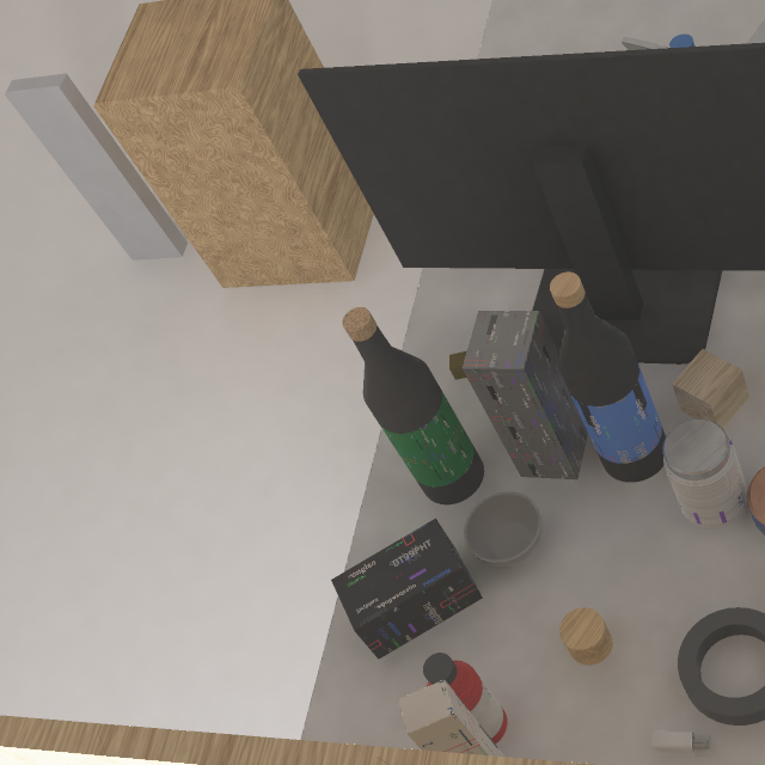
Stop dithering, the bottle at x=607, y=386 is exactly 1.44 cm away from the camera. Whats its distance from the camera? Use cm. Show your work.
1.44 cm can't be right, so I'll go by the picture.
Actual span ≈ 7.5 cm
Endpoints: (569, 391), (638, 361)
Apparent span = √((638 − 569)² + (391 − 361)²) = 75 px
Focal length ≈ 1430 px
Depth = focal length × actual span / apparent span = 1430 × 7.5 / 75 = 143.0 cm
